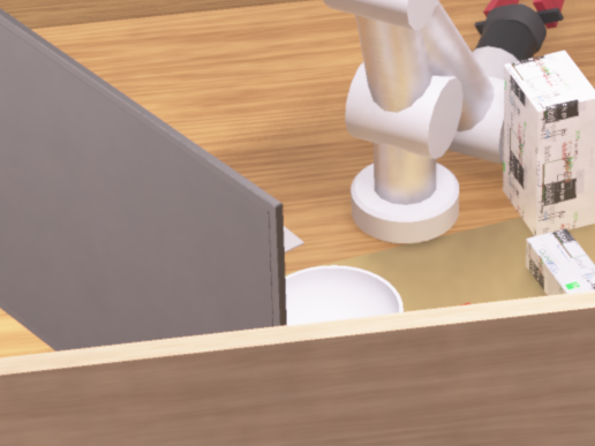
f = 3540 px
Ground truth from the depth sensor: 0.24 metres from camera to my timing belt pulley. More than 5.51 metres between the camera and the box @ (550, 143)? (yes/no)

no

